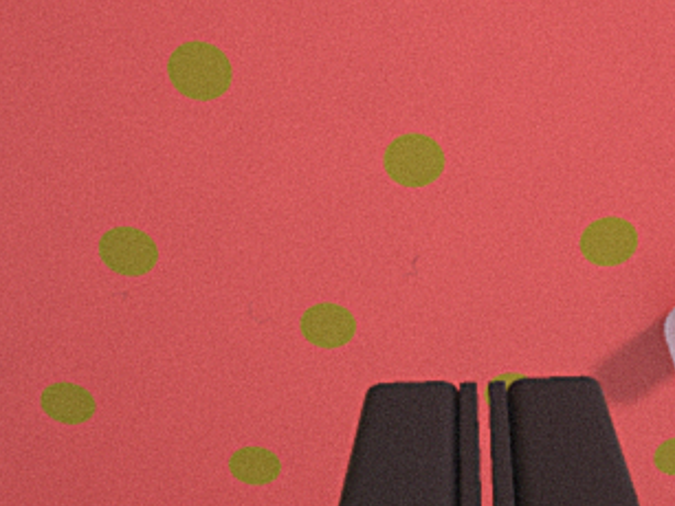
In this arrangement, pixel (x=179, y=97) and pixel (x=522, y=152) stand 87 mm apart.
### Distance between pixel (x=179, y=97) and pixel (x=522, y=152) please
87 mm

